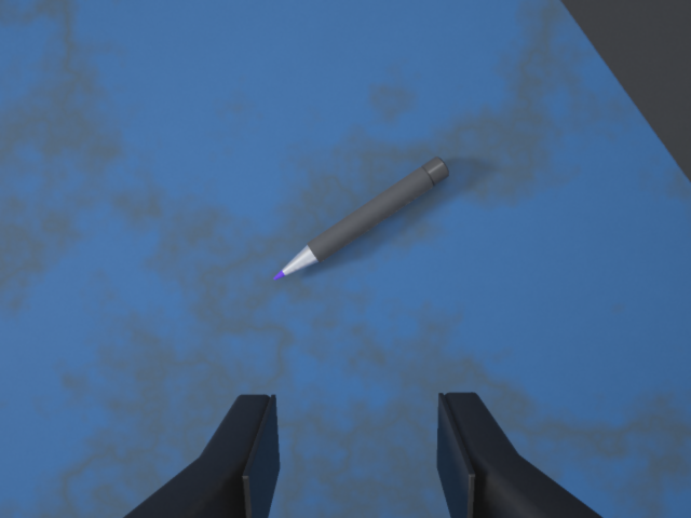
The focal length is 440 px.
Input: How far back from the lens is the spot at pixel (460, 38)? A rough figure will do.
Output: Around 24 centimeters.
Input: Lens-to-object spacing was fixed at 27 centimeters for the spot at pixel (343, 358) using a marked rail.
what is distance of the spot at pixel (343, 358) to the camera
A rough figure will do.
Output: 27 centimeters.
